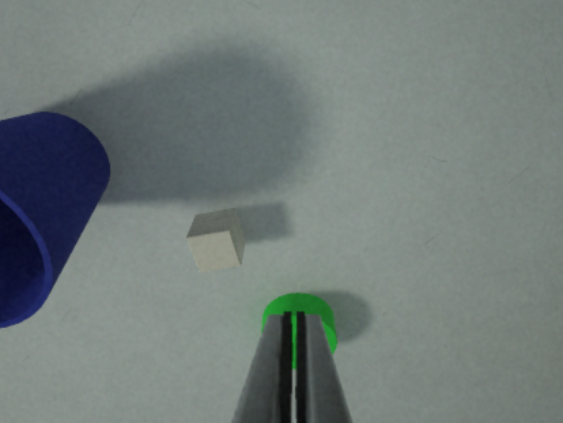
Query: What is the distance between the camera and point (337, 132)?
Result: 21.6 centimetres.
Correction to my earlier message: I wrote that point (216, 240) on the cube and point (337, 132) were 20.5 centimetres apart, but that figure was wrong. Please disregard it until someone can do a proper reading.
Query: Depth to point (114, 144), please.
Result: 22.3 centimetres.
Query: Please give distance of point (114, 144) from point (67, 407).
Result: 25.8 centimetres.
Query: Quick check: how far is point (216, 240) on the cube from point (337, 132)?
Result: 9.2 centimetres.
